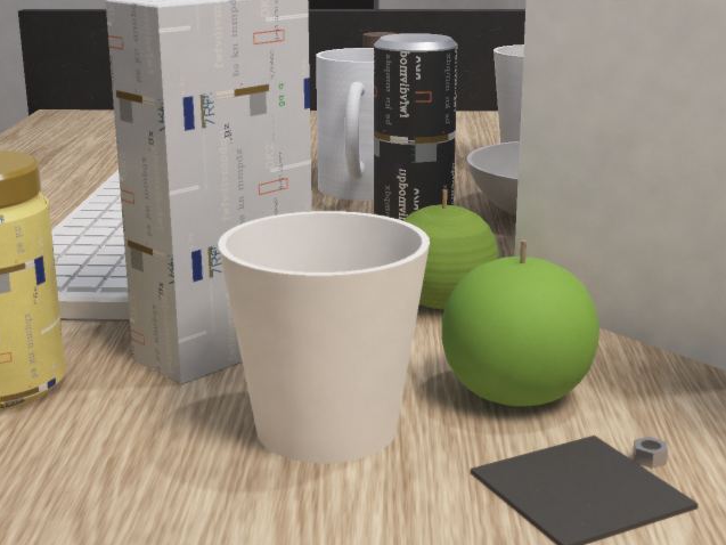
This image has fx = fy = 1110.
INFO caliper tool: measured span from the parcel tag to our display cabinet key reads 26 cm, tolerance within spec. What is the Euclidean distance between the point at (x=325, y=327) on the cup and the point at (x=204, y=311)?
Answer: 11.8 cm
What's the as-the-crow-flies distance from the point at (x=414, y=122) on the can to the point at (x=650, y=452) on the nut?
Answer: 30.4 cm
